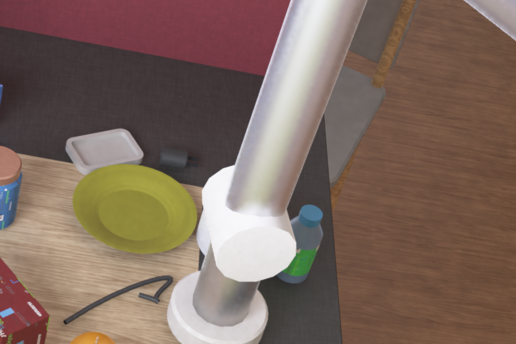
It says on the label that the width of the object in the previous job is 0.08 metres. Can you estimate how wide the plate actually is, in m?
My estimate is 0.17 metres.
